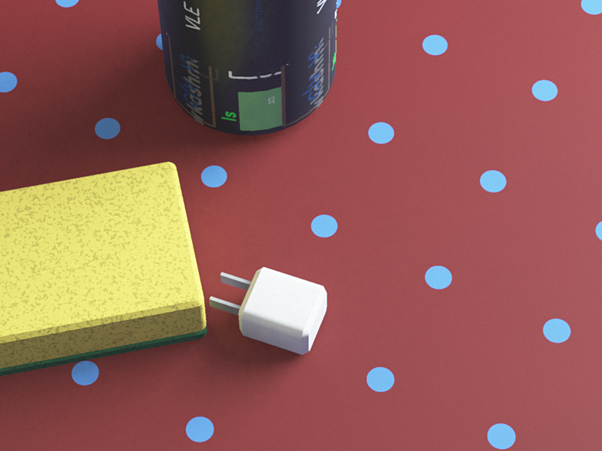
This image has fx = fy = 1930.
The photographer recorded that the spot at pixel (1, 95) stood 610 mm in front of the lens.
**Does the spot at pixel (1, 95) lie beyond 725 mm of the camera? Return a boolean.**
False

